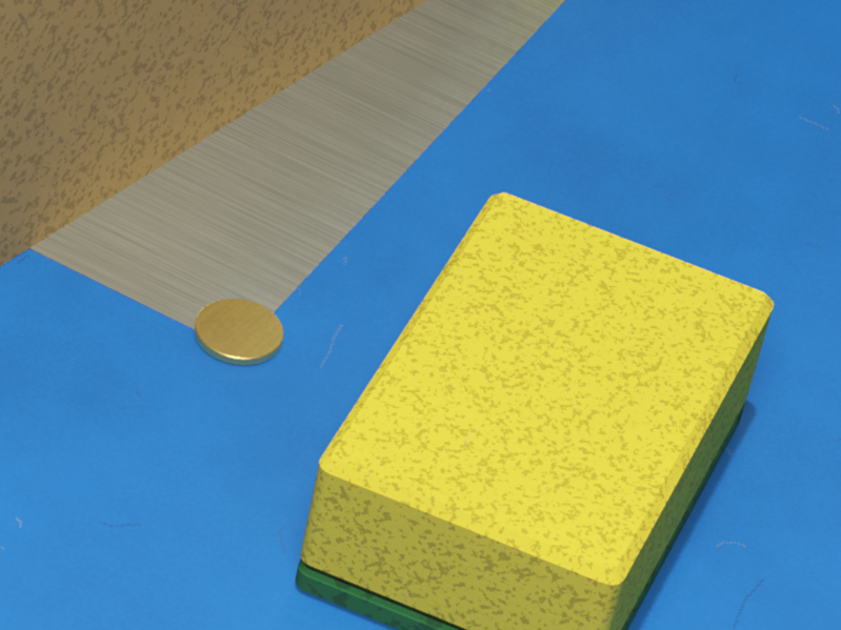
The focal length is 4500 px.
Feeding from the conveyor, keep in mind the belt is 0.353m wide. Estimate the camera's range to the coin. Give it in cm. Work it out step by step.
Physical size ≈ 1.8 cm
Edges: (194, 323), (282, 340)
Size in the image = sqrt((282 - 194)^2 + (340 - 323)^2) = 90 px
Distance = focal length * physical size / size in the image = 4500 * 1.8 / 90 = 90.0 cm
